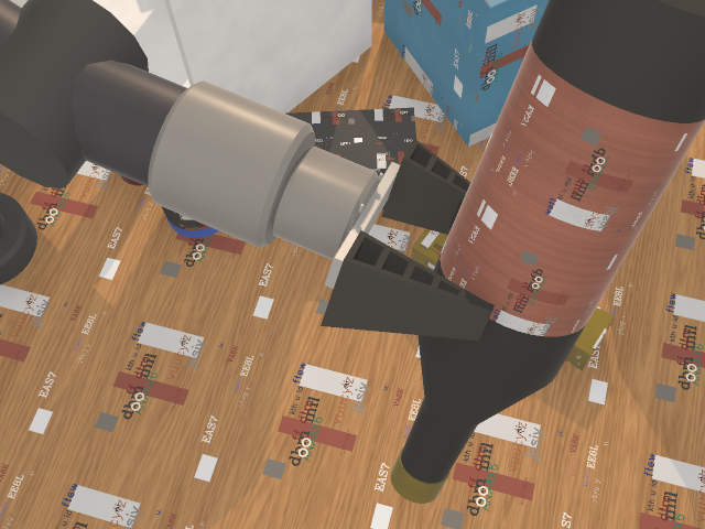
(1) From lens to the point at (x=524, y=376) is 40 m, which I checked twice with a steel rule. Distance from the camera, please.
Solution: Roughly 40.2 centimetres. The 40 m figure must have the wrong number or unit.
